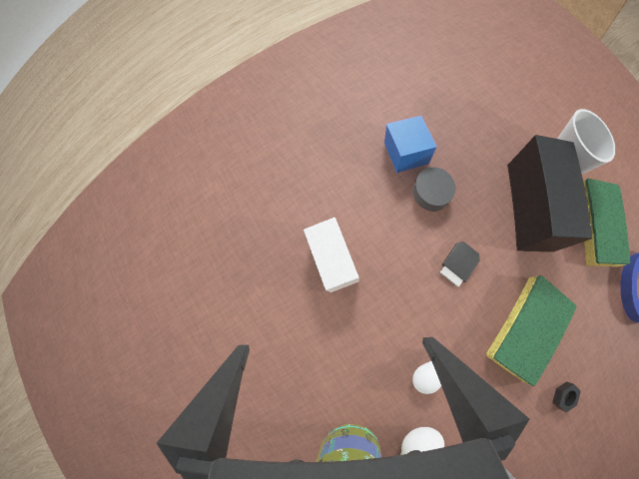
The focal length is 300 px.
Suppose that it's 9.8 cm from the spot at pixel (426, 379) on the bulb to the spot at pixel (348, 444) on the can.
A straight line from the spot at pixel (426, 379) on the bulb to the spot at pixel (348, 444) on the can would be 9.8 cm long.
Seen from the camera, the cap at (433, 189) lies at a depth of 31.1 cm.
